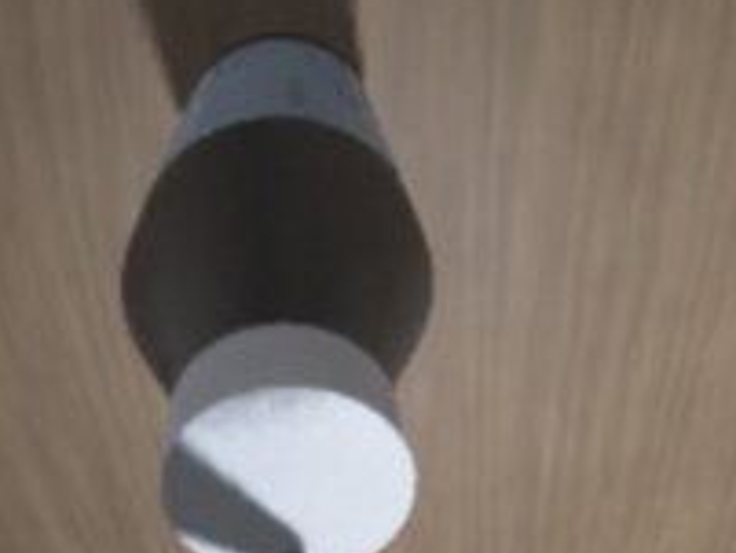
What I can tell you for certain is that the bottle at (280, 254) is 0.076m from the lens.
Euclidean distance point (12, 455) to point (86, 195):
0.079m.
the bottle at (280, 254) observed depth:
0.076m.
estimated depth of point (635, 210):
0.186m.
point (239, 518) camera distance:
0.065m.
